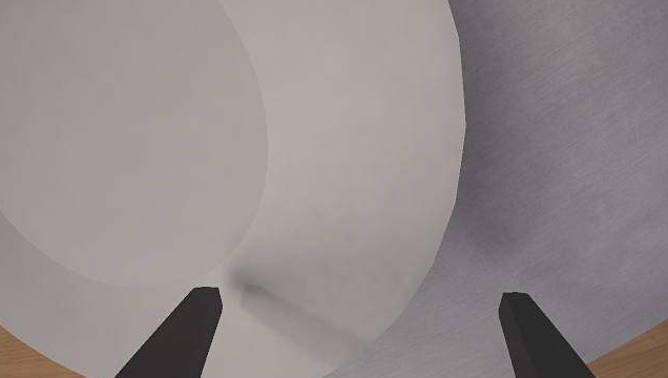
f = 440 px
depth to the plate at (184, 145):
9.8 centimetres
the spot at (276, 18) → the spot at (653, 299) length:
14 centimetres
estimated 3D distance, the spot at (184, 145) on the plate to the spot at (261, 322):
5.2 centimetres
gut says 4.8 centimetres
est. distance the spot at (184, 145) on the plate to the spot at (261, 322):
5.2 centimetres
